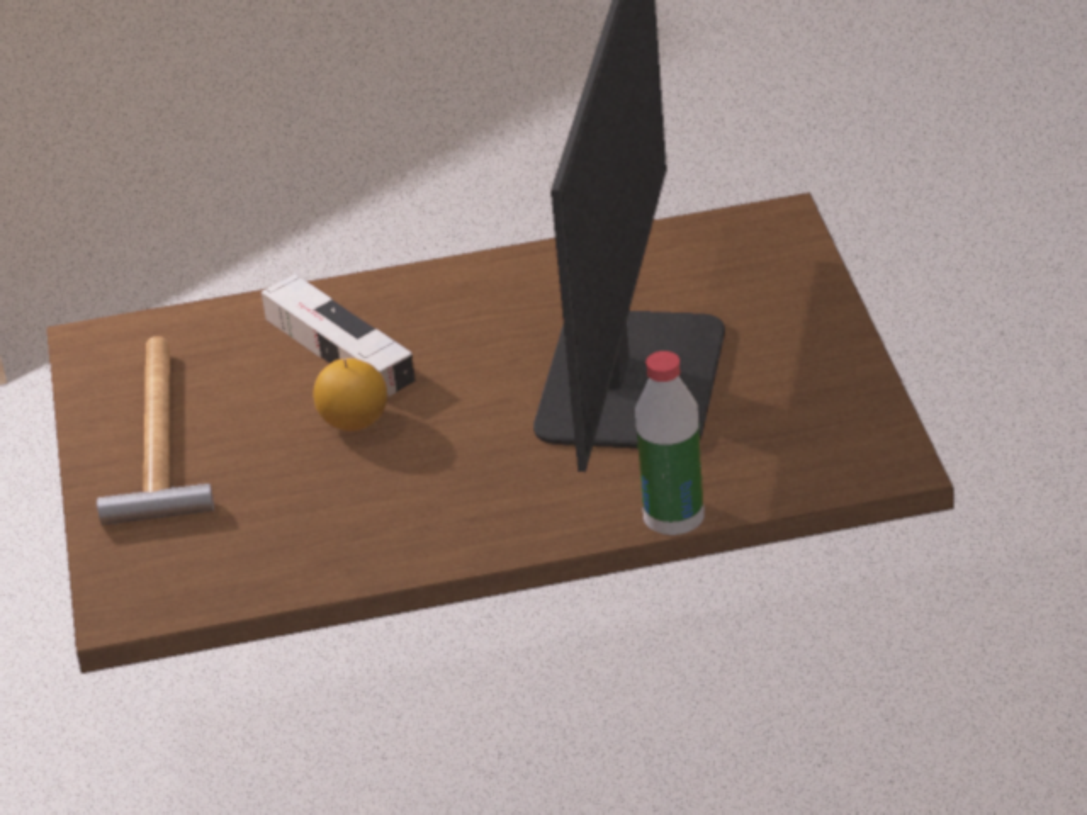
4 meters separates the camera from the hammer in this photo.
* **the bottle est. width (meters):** 0.08
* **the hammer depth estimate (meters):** 4
